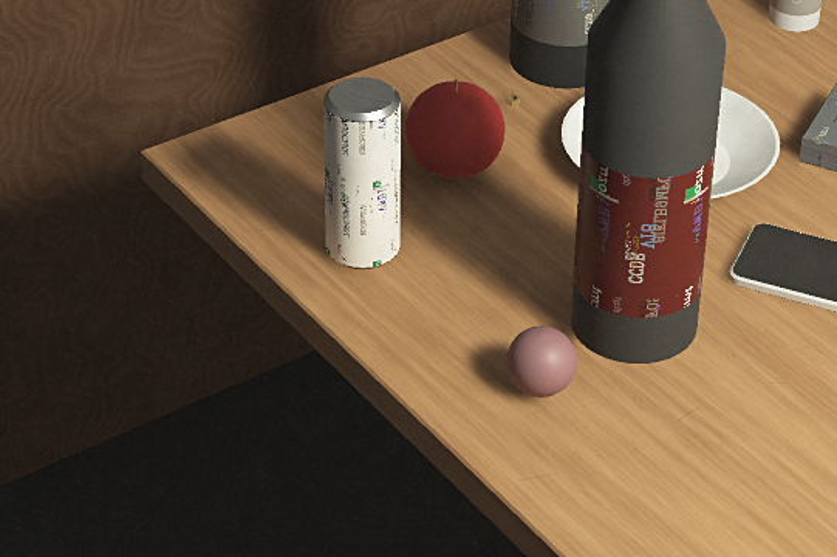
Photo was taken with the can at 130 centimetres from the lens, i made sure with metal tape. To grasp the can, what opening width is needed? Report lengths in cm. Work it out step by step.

Distance from the camera = 130.0 cm, as given
Endpoints: (325, 173), (399, 173)
Size in the image = 399 - 325 = 74 px
Focal length: about 2320 px
Actual size = distance from the camera * size in the image / focal length = 130.0 * 74 / 2320 = 4.1 cm
